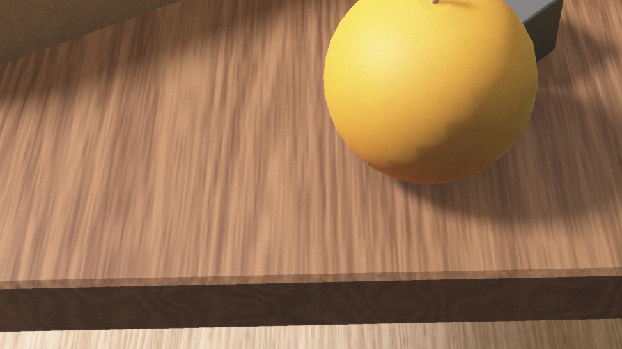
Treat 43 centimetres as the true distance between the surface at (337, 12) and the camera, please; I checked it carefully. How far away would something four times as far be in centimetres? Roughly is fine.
172 centimetres
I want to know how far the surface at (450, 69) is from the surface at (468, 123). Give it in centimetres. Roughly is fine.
2 centimetres
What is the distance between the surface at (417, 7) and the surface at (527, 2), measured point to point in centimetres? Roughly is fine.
8 centimetres
